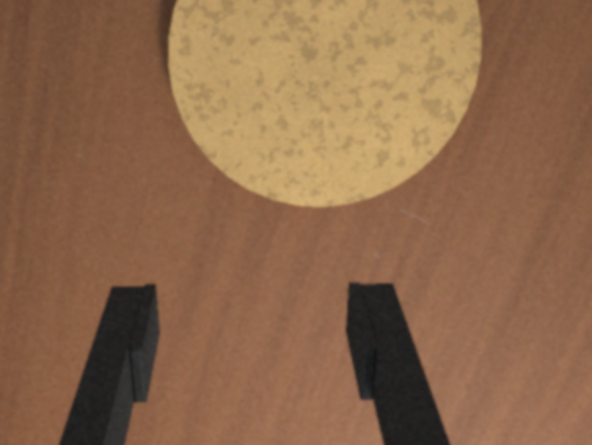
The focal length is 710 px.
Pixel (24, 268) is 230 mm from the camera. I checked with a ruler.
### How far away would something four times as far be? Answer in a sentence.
That would be 920 mm.

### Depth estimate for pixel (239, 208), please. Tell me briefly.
226 mm.

